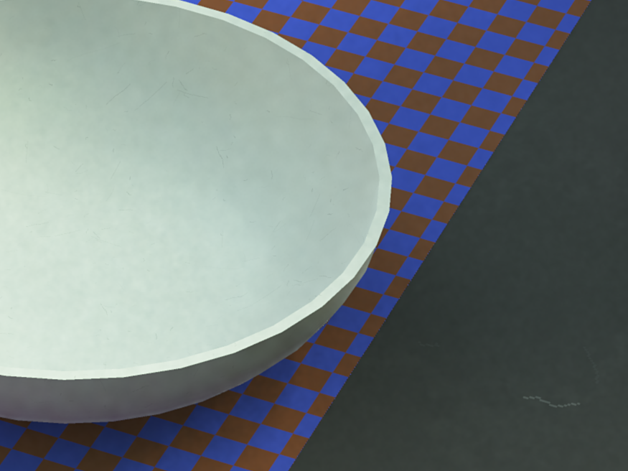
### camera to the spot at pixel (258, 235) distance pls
1113 mm

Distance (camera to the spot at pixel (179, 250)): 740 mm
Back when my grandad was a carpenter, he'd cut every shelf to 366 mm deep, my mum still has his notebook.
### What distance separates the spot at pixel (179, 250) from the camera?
740 mm

